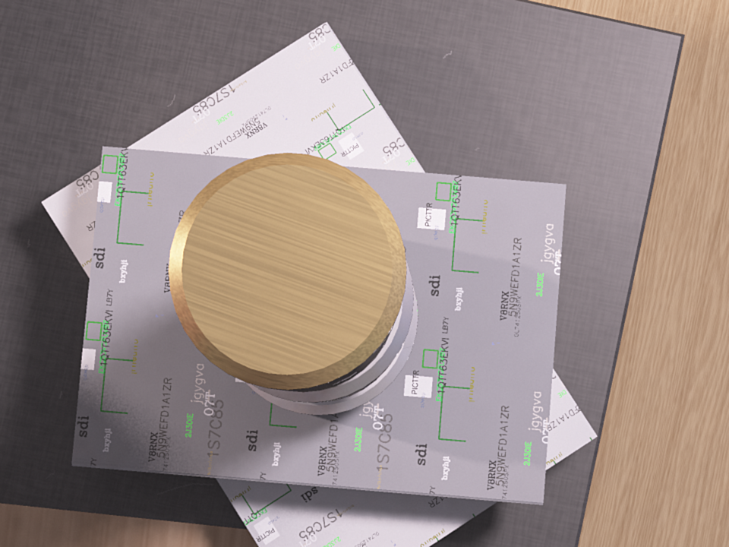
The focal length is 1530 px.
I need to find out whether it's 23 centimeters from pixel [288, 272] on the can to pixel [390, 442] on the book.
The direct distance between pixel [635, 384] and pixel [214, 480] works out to 76.4 centimeters.
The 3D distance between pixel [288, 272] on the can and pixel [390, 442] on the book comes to 27.4 centimeters.
